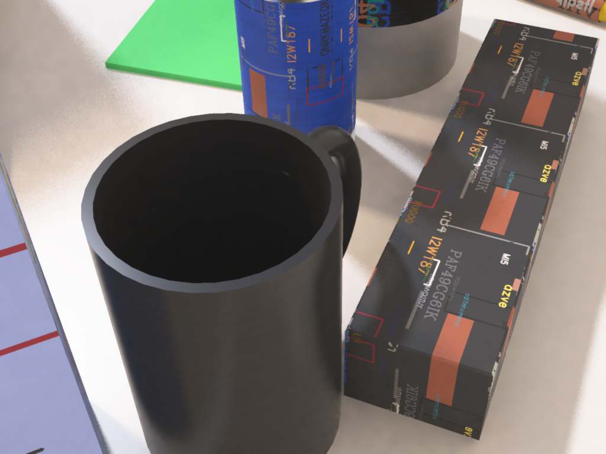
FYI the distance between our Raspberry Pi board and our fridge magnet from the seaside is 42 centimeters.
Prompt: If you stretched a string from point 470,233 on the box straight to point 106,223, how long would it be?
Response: 12.8 centimeters.

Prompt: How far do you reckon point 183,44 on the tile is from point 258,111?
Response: 11.1 centimeters.

